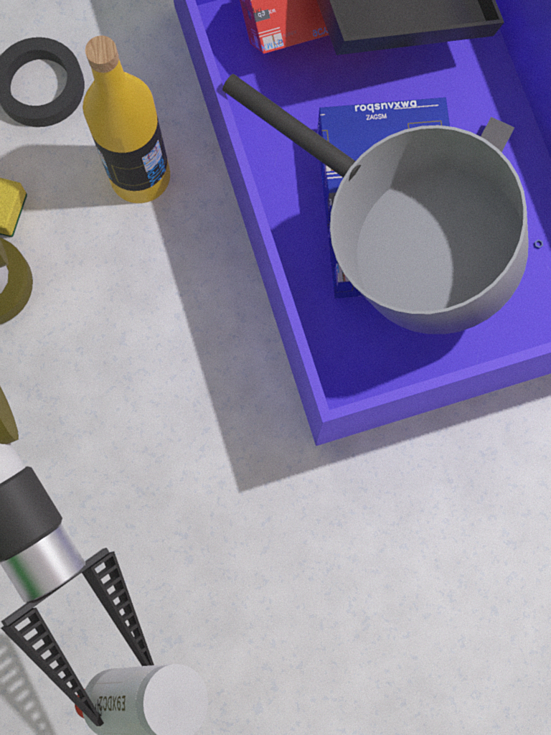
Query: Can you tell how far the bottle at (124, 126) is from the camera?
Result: 42.6 inches
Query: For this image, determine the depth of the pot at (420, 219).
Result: 46 inches
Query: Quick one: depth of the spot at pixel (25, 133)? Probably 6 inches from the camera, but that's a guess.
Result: 50.9 inches
